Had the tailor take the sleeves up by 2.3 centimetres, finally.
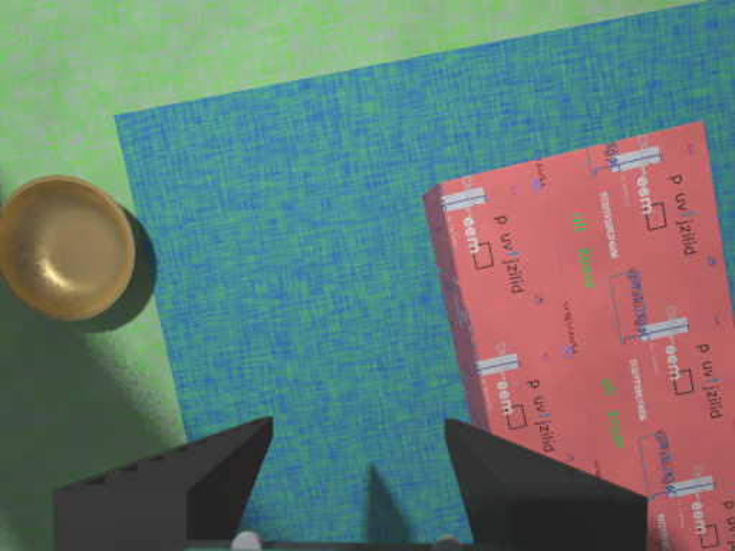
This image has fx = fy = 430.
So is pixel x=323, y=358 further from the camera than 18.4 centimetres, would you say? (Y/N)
Y

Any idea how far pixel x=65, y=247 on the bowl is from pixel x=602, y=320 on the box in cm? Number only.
31.7

